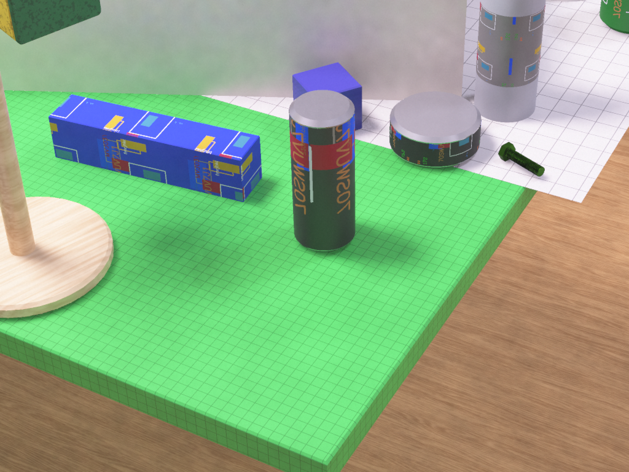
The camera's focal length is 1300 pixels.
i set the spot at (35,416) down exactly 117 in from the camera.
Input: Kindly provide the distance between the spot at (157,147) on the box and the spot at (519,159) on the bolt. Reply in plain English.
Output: It comes to 17 in.
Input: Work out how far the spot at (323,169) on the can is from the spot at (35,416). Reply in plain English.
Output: 70 in
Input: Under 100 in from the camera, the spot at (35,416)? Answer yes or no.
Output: no
